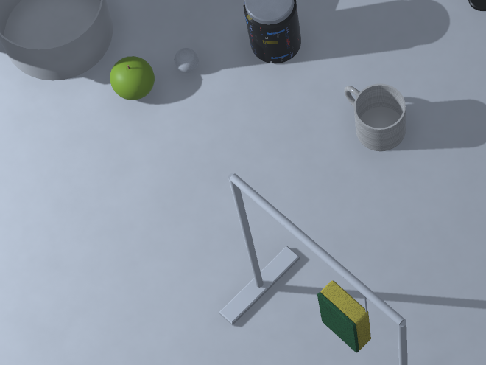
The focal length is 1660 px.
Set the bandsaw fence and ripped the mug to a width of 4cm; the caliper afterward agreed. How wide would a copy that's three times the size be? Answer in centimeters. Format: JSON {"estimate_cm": 12}
